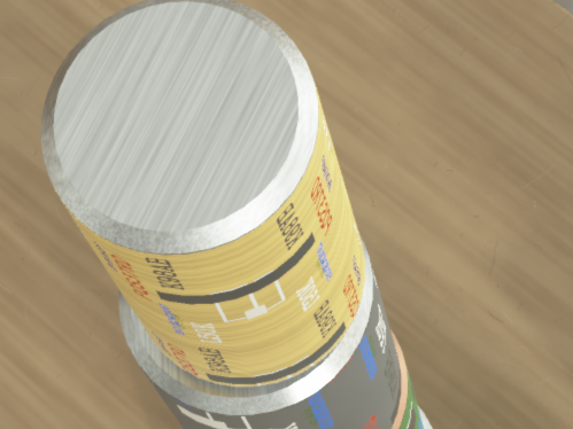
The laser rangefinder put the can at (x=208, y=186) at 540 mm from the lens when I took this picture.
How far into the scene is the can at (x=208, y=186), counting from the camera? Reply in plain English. Seen from the camera, the can at (x=208, y=186) lies at a depth of 540 mm.
